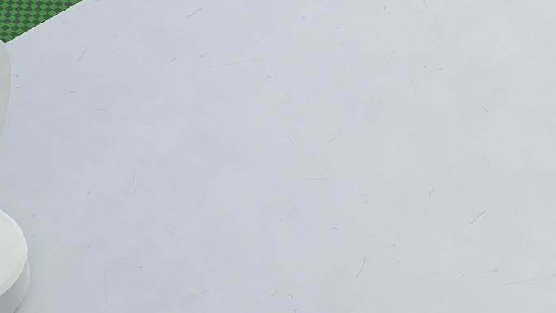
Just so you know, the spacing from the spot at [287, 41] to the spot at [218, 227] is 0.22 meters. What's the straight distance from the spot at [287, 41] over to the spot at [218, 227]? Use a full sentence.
A string stretched from the spot at [287, 41] to the spot at [218, 227] would measure 0.22 meters.
